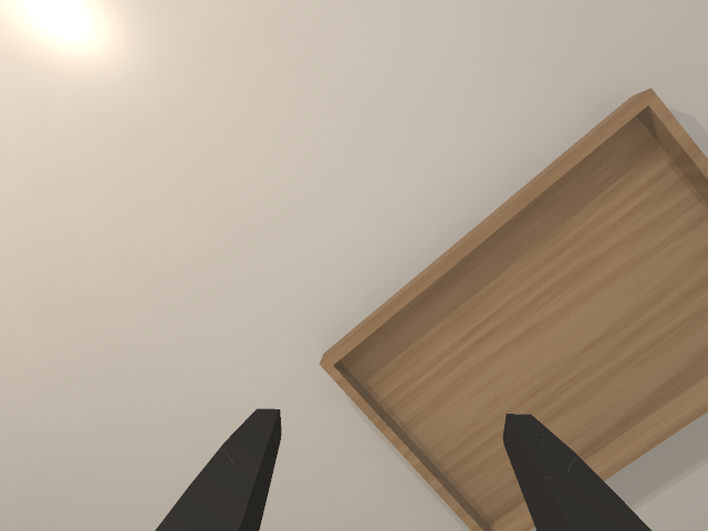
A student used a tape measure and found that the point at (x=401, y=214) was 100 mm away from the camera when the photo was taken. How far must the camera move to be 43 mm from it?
57 mm.
